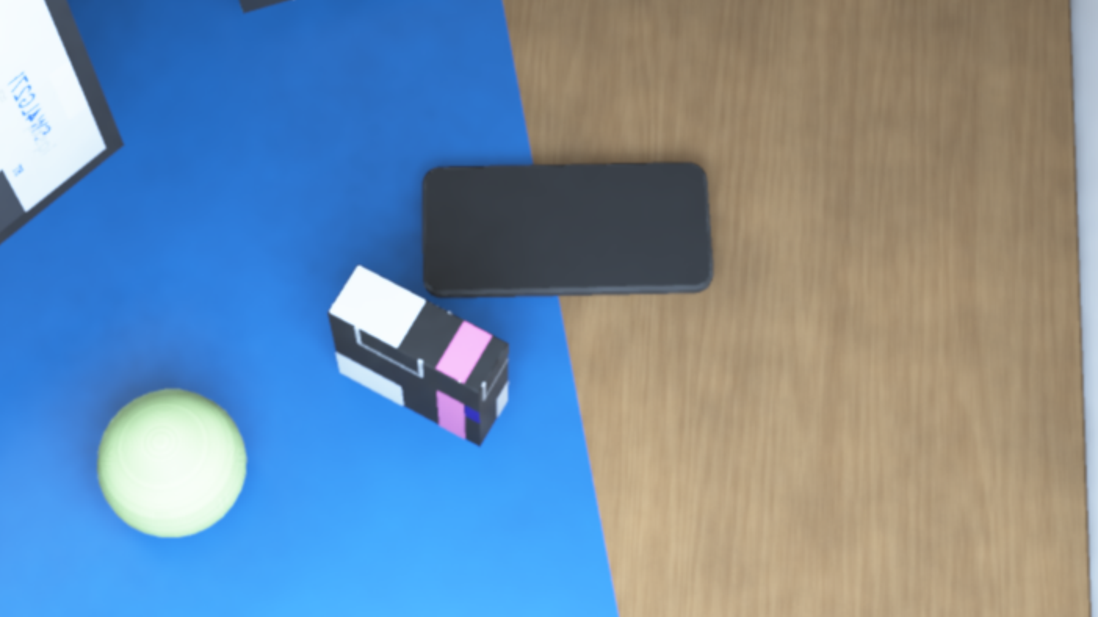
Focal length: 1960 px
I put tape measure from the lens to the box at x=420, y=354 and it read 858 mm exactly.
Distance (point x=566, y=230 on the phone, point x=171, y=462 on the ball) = 229 mm.
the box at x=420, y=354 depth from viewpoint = 858 mm.
